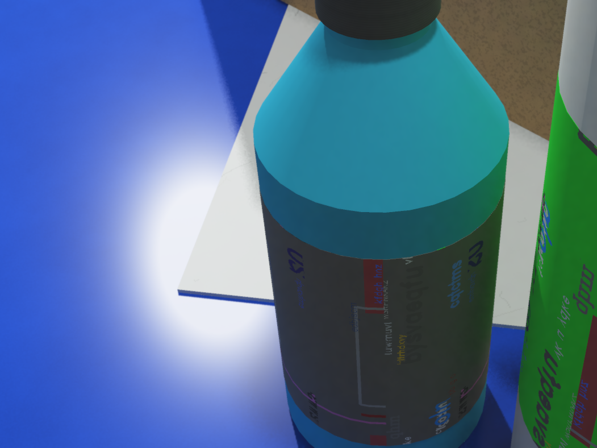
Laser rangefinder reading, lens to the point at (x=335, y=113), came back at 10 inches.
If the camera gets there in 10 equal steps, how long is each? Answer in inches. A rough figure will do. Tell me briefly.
Going by the figure you gave, it's 1 inch.

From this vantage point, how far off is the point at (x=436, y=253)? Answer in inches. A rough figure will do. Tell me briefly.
The distance from the camera to the point at (x=436, y=253) is 11 inches.

